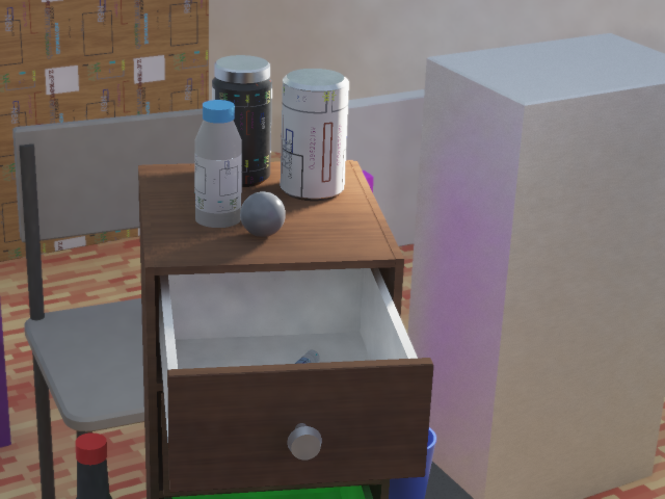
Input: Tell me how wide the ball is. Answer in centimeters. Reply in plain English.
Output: Something like 4 centimeters.
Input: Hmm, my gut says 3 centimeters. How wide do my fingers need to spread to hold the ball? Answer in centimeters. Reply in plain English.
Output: Something like 4 centimeters.
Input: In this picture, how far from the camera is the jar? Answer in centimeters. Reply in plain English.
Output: I'd say 134 centimeters.
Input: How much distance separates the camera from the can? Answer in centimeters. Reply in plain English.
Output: Roughly 131 centimeters.
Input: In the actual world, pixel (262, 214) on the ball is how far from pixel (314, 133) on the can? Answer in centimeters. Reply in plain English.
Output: About 12 centimeters.
